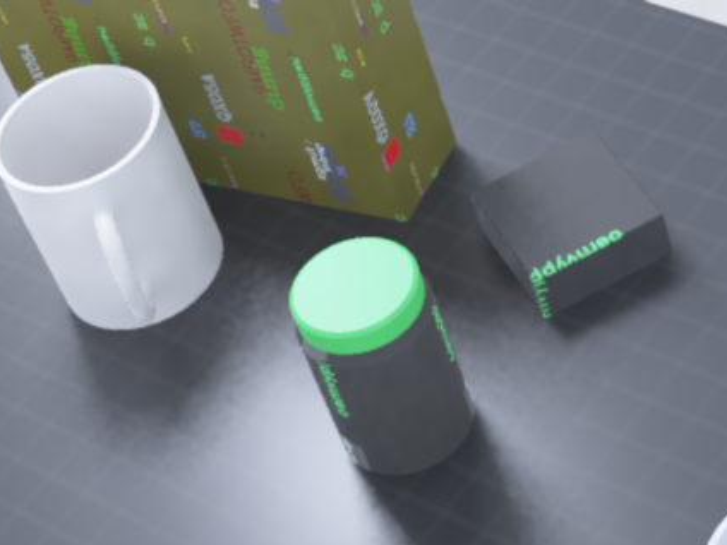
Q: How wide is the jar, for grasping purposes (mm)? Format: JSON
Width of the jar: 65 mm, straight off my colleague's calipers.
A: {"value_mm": 65}
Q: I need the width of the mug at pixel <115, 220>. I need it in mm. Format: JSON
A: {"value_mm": 89}
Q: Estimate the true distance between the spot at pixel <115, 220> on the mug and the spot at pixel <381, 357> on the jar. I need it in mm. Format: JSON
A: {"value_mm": 199}
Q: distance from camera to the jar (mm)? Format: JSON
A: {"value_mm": 1159}
